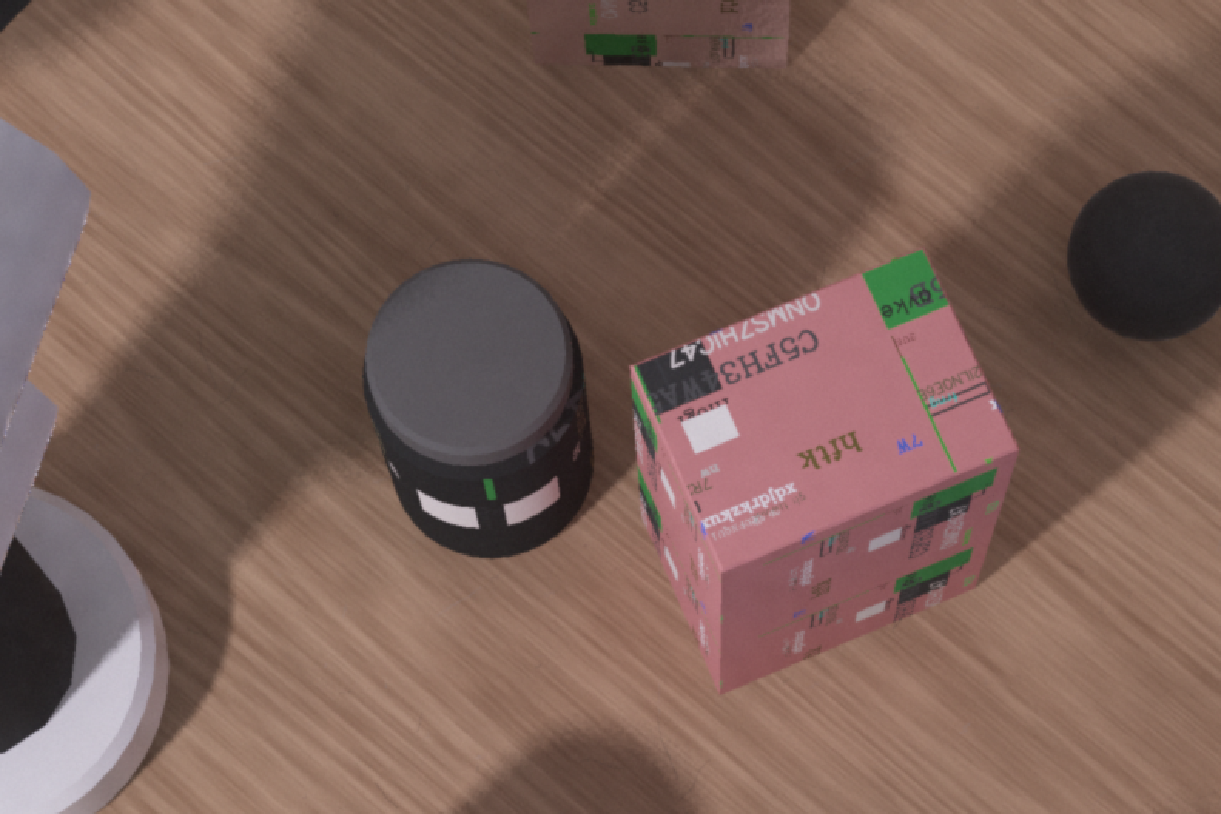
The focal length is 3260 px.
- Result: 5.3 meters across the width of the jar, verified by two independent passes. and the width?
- It looks closer to 0.066 meters, so I'd double-check that 5.3 meters.
